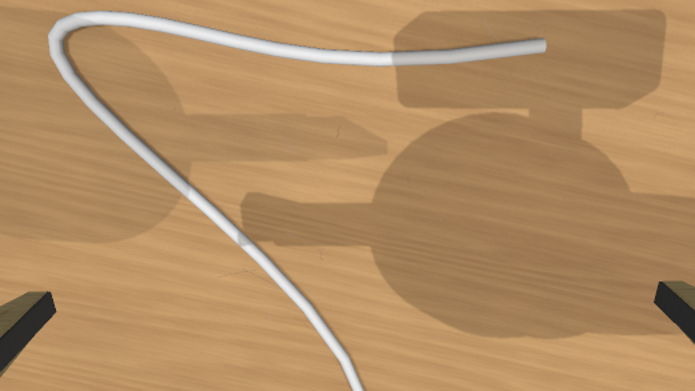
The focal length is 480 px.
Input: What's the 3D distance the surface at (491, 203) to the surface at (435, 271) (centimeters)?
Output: ~3.2cm.
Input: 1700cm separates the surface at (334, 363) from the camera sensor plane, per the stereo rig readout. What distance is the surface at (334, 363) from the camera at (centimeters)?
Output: I think there's been a mix-up: it looks like 19.2cm, not 1700cm.
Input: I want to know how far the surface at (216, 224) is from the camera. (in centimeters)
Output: ~16.7cm.
